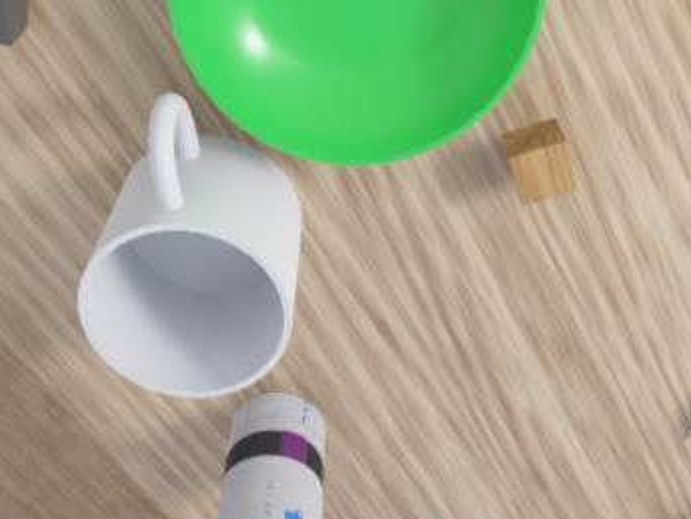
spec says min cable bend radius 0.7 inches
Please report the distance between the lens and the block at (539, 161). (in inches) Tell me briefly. Approximately 16 inches.
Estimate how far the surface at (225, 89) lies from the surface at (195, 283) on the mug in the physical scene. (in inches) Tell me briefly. 4.8 inches or so.
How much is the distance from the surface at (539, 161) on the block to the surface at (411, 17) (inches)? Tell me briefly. About 3.3 inches.
